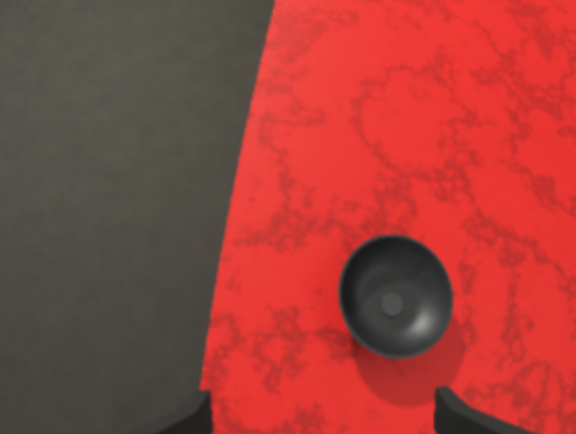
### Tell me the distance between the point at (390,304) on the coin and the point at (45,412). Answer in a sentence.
I get 1.054 meters.

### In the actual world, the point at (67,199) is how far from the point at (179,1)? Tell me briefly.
About 0.799 meters.

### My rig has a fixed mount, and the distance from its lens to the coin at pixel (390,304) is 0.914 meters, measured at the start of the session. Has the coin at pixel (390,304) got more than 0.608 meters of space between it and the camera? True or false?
True

